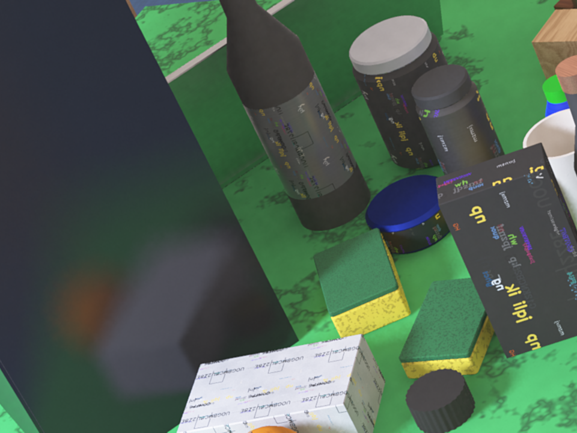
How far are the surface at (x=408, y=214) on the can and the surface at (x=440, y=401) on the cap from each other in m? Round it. 0.3 metres
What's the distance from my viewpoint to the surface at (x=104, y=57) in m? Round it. 1.8 metres
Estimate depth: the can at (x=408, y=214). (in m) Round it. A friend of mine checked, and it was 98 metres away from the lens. I think there's been a mix-up: it looks like 2 metres, not 98 metres.
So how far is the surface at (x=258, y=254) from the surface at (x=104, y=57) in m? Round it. 0.4 metres
